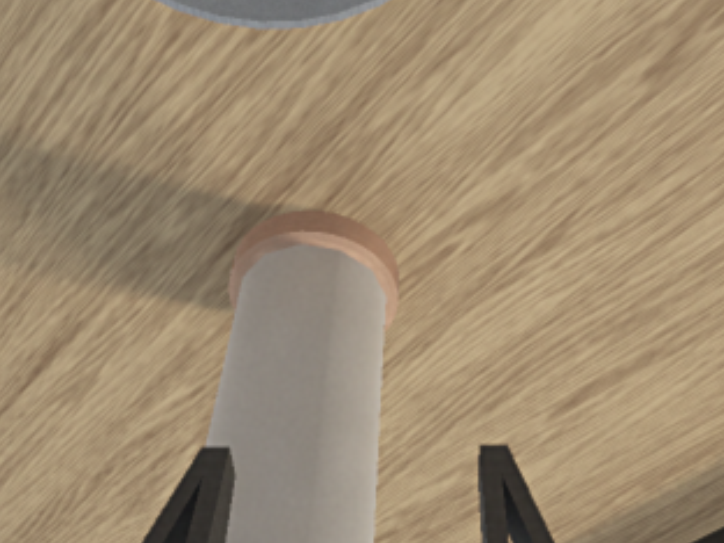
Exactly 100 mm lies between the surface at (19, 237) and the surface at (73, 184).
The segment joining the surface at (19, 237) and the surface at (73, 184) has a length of 100 mm.
